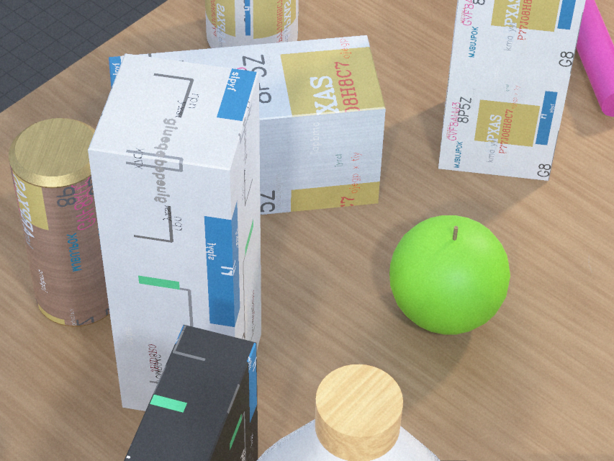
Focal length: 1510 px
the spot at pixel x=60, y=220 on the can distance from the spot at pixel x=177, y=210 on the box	127 mm
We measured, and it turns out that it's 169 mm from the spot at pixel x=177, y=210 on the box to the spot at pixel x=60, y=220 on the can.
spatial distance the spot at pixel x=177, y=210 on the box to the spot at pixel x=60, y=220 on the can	169 mm
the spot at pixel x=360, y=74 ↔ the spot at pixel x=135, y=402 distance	330 mm
